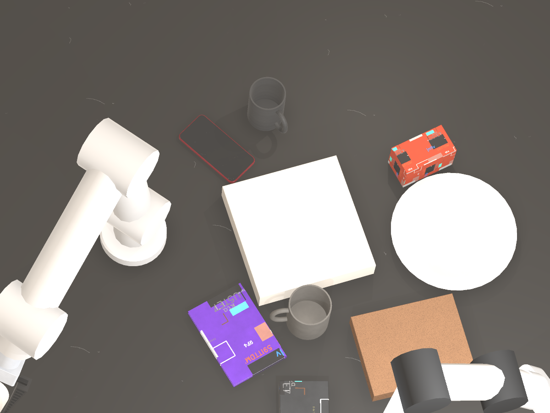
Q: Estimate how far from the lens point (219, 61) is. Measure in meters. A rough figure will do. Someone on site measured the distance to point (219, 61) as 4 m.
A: 4
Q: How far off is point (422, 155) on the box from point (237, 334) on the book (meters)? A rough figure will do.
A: 0.5
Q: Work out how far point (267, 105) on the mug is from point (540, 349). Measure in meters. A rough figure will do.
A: 0.7
